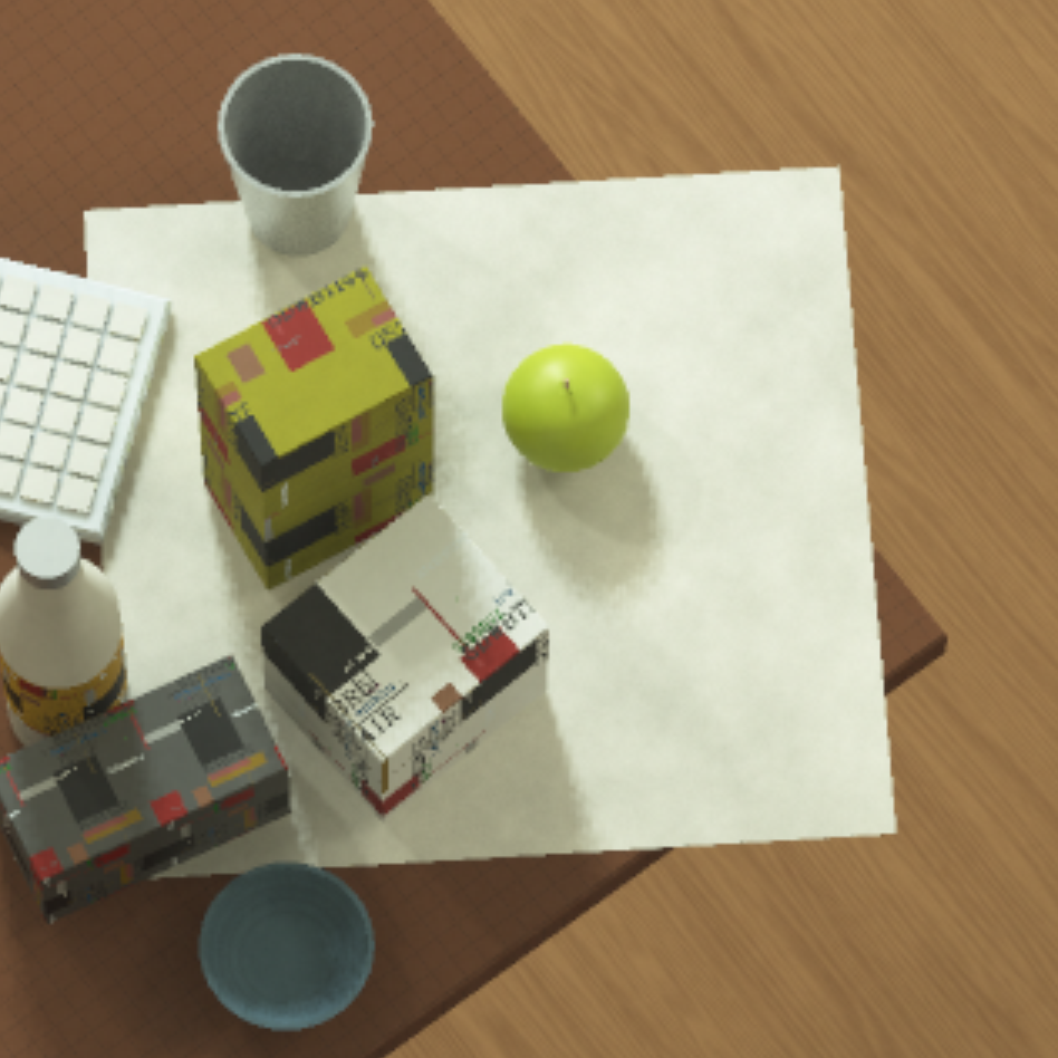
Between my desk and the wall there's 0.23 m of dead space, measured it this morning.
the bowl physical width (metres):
0.08
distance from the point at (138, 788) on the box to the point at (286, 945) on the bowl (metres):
0.11
